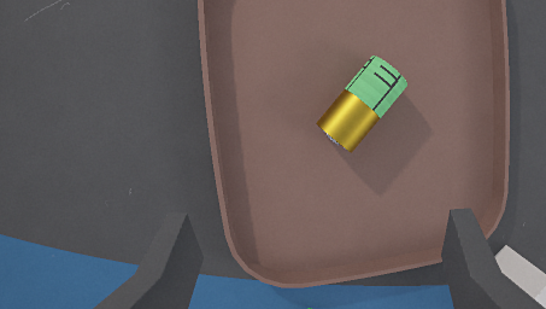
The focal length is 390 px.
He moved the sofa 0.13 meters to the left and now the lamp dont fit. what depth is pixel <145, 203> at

0.239 meters

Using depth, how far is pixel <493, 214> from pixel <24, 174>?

0.321 meters

